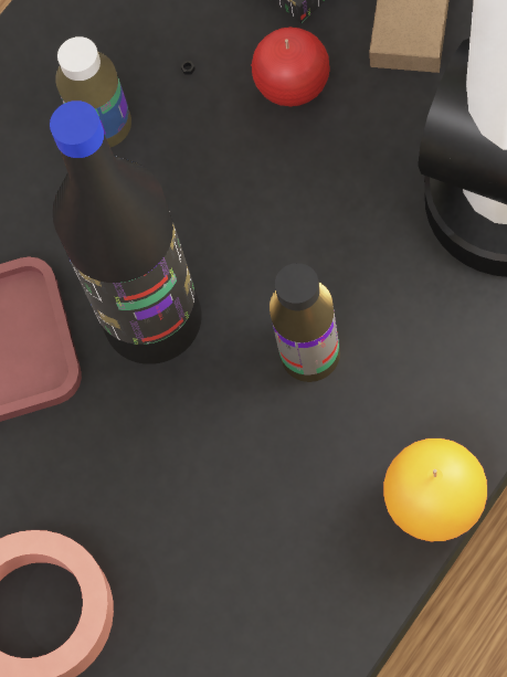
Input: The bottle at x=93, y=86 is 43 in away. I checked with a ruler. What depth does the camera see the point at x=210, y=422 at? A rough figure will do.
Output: Roughly 42 in
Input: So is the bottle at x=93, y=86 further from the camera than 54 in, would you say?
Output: Nope
